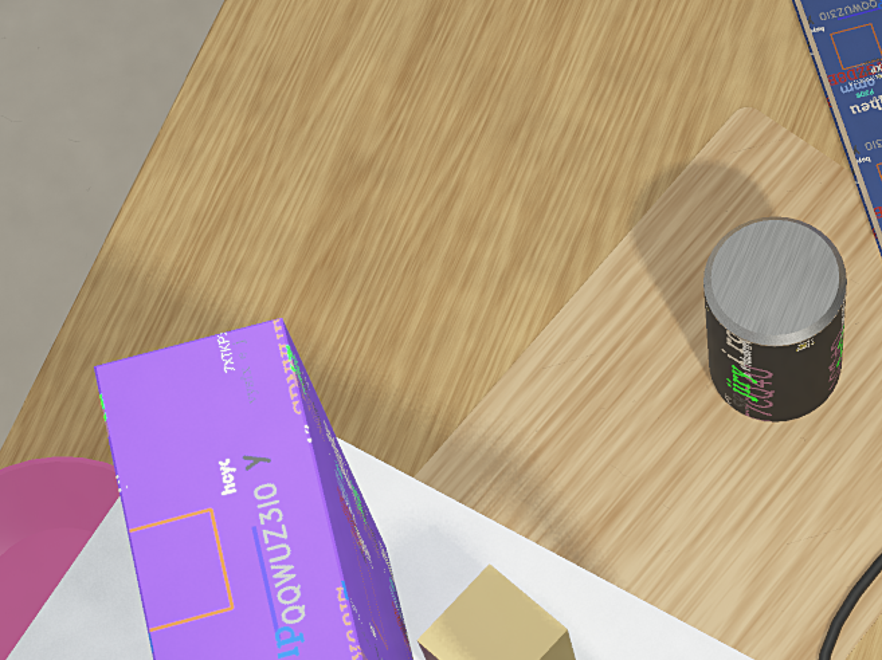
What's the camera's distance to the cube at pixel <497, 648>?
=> about 86.2 cm
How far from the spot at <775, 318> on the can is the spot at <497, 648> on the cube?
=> about 40.2 cm
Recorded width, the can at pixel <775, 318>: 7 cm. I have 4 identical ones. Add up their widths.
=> 28 cm
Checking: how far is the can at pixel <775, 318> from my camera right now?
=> about 121.8 cm
